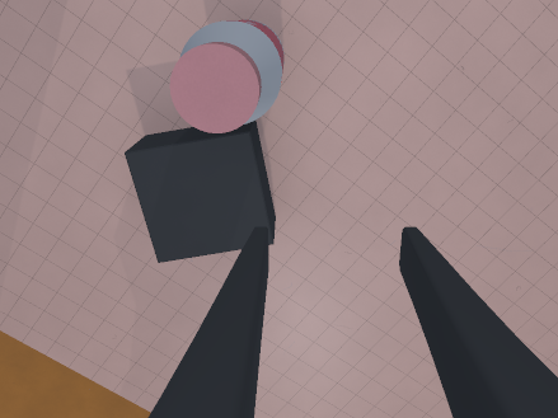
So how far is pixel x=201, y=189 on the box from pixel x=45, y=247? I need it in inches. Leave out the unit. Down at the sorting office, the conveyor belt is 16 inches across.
5.6
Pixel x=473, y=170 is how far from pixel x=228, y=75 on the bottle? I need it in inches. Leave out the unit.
8.5
